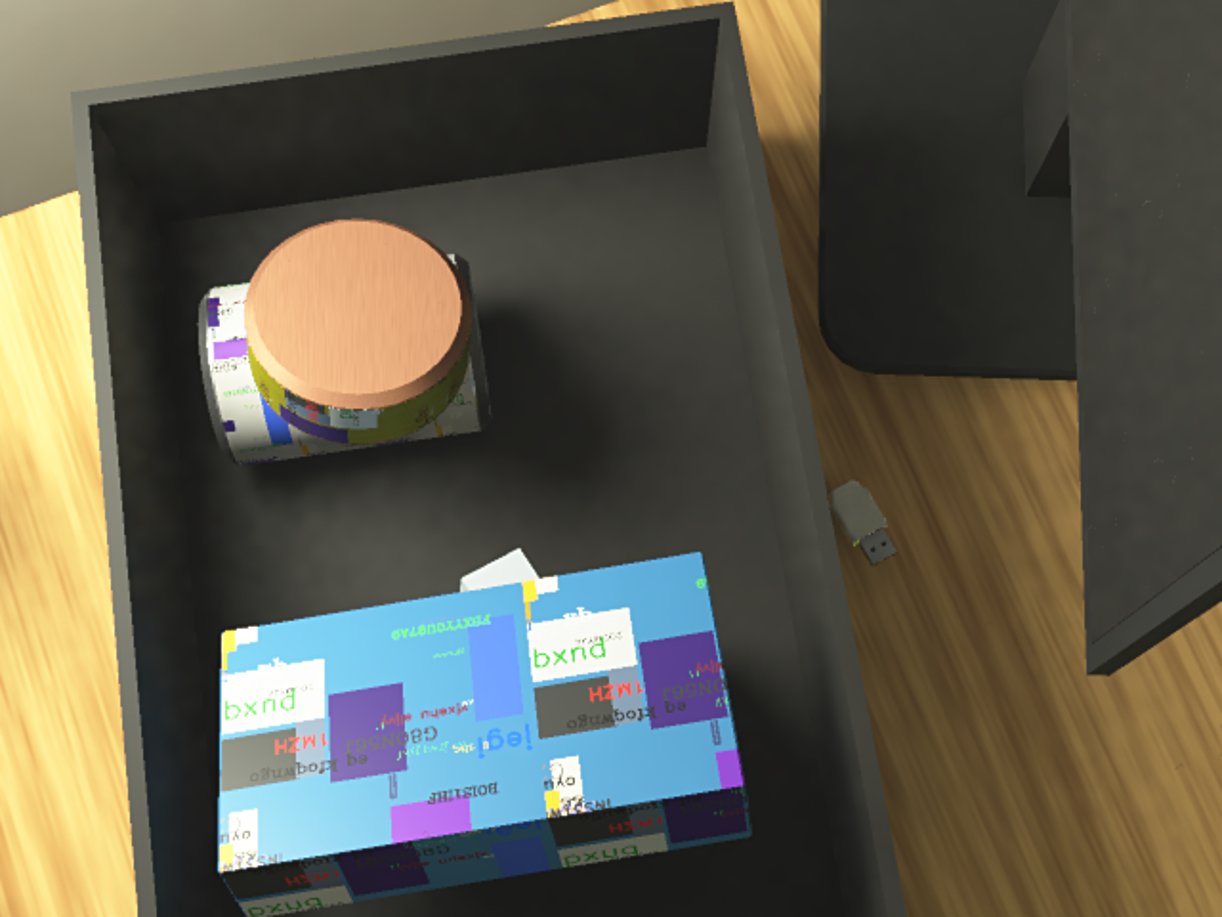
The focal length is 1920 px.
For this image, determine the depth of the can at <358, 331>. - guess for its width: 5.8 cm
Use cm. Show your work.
Physical size ≈ 8.2 cm
Endpoints: (245, 332), (468, 332)
Apparent size = 468 − 245 = 223 px
Distance = focal length × physical size ÷ apparent size = 1920 × 8.2 ÷ 223 = 70.6 cm
